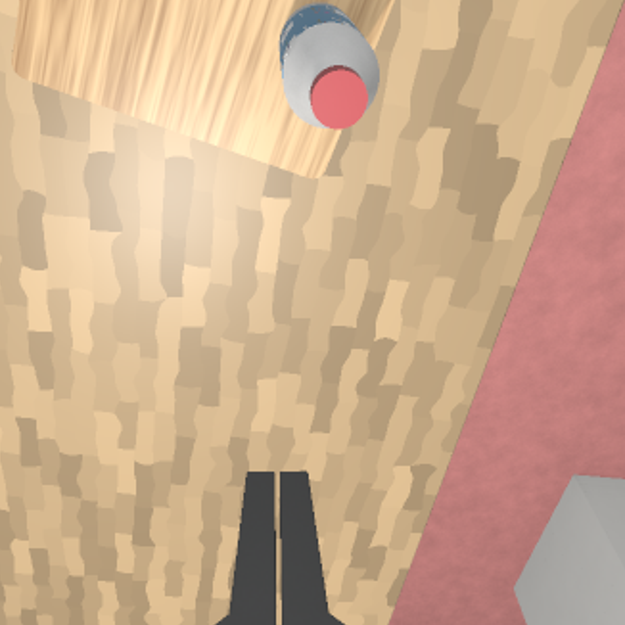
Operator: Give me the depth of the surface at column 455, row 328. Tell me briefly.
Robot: Depth: 0.632 m.
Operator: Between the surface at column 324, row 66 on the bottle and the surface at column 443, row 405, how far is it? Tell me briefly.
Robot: My estimate is 0.409 m.
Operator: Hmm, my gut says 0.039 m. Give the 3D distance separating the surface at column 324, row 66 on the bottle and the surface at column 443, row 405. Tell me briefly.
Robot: Straight line: 0.409 m.
